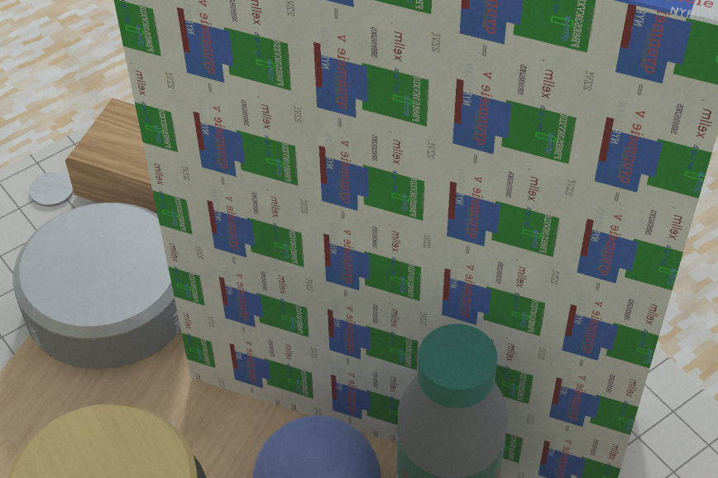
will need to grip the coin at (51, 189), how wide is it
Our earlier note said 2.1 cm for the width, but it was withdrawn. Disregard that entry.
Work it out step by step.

Depth ≈ 72.3 cm
Endpoints: (30, 195), (70, 184)
Span in the image = √((70 - 30)² + (195 - 184)²) = 41 px
Focal length ≈ 1320 px
True span = depth × span in the image / focal length = 72.3 × 41 / 1320 = 2.2 cm
